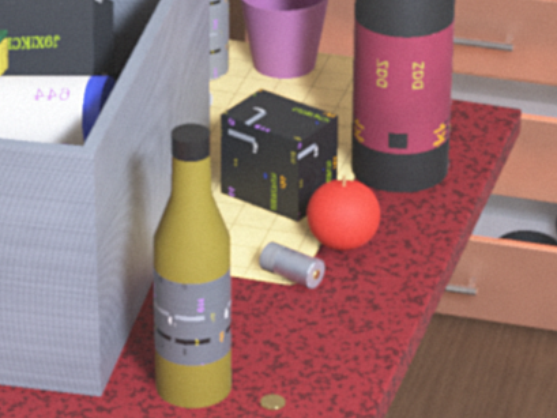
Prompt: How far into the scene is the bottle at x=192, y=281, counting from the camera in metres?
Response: 2.11 m

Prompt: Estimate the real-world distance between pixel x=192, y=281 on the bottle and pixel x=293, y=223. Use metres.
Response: 0.31 m

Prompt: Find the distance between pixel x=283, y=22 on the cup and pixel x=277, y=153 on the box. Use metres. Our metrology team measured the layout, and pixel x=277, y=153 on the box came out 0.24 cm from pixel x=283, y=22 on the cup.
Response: That 0.24 cm doesn't fit this picture. I'd estimate 0.24 m.

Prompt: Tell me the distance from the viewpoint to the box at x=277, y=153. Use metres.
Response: 2.39 m

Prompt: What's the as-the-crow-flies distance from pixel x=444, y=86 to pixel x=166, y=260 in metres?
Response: 0.42 m

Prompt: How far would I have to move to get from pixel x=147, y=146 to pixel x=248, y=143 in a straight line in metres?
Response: 0.17 m

